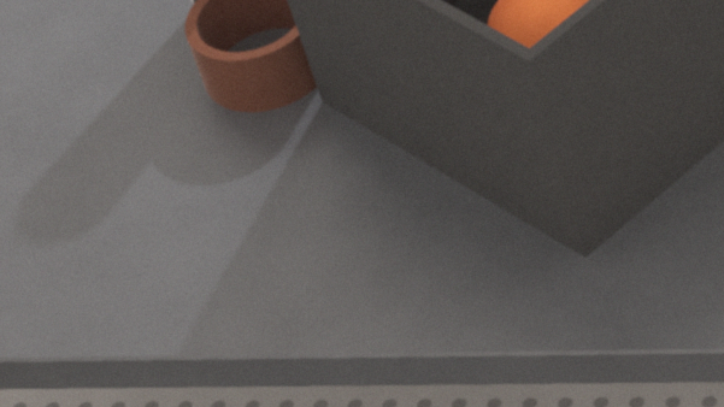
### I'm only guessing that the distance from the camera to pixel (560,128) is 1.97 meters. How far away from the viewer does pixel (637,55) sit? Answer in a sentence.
Pixel (637,55) sits about 2.28 meters away.

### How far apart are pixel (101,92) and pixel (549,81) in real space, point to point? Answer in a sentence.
It comes to 0.44 meters.

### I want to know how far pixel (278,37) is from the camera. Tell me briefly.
Around 2.56 meters.

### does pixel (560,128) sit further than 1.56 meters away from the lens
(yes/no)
Yes

